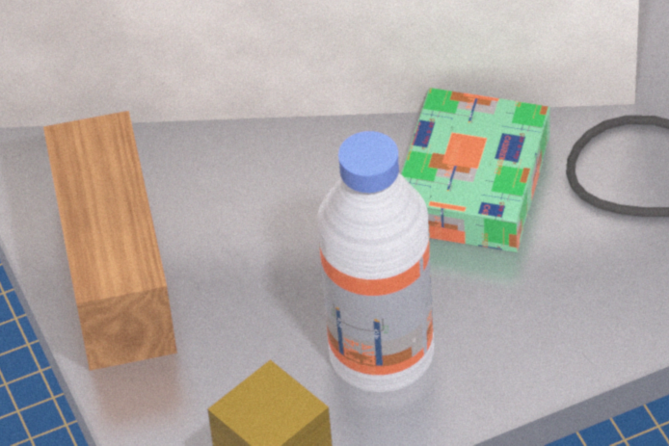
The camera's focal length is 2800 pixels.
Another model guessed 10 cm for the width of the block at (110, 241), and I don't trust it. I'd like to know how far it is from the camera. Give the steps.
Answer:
Real size ≈ 4.8 cm
Edge pixels: (66, 248), (154, 231)
Apparent size = sqrt((154 - 66)^2 + (248 - 231)^2) = 90 px
Depth = focal length * real size / apparent size = 2800 * 4.8 / 90 = 149.3 cm
